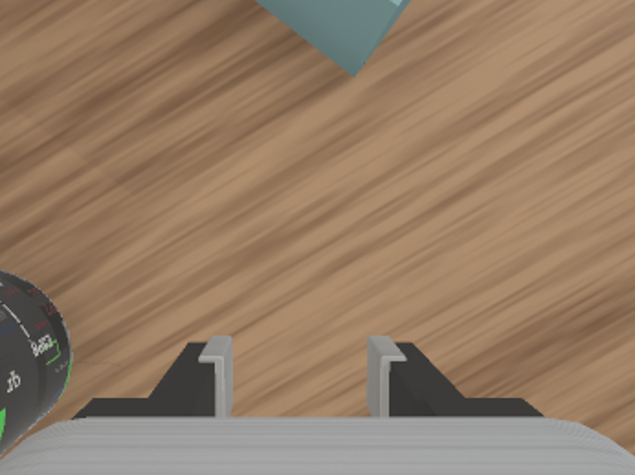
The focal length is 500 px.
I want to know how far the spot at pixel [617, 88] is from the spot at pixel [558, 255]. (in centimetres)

7.3

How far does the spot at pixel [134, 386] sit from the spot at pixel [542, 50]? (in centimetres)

22.4

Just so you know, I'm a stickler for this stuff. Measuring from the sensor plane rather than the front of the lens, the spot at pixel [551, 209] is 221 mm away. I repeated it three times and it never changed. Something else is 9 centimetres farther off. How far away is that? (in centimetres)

31.1

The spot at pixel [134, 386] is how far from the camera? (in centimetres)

21.1

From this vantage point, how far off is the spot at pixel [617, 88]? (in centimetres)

22

